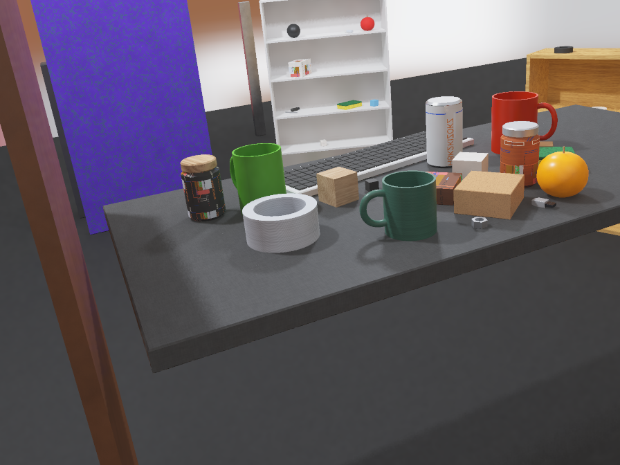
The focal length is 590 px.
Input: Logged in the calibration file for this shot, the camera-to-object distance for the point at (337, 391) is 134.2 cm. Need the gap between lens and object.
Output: 134.2 cm
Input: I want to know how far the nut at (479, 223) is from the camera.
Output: roughly 70.3 cm
